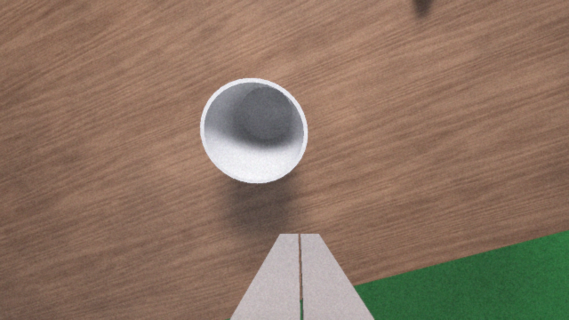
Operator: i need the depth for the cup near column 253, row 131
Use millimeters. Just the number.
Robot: 331
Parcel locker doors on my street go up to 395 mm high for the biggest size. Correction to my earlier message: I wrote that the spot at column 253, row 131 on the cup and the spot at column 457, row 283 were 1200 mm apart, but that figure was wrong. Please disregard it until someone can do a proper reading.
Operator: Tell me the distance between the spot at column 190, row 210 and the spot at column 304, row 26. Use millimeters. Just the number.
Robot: 244
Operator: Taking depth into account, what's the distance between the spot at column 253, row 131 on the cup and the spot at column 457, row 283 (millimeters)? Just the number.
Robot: 1283
